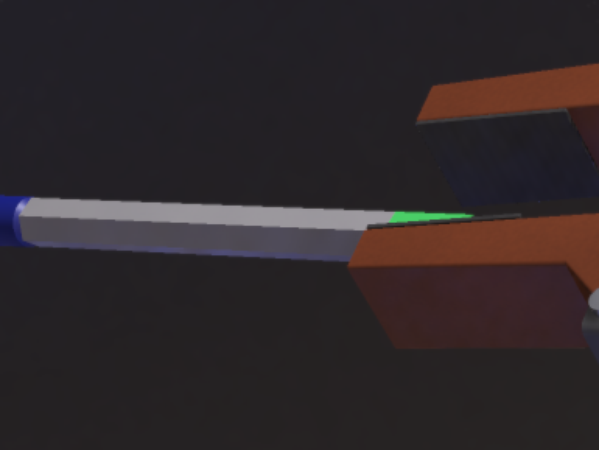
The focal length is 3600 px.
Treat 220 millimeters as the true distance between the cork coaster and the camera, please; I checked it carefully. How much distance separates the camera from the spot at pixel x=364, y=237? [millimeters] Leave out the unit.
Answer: 502
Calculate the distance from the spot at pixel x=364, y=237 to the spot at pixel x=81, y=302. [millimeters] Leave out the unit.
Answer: 159
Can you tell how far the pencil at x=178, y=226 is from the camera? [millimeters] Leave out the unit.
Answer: 534
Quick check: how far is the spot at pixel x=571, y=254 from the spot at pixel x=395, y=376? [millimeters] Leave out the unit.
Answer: 264
